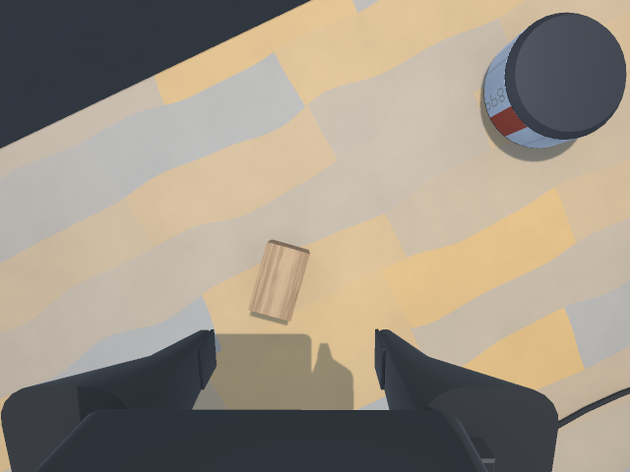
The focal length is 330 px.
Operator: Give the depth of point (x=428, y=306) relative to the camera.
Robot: About 10.3 inches from the camera.
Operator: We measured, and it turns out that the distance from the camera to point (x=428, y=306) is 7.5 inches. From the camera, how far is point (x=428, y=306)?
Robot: 7.5 inches from the camera.
